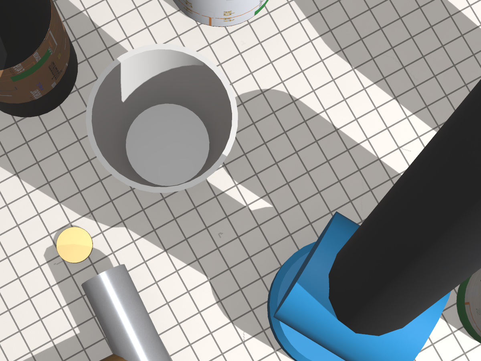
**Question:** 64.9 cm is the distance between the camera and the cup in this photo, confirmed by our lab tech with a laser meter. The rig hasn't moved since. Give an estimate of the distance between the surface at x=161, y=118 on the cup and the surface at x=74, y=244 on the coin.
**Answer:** 8.6 cm

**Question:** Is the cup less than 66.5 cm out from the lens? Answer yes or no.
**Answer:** yes

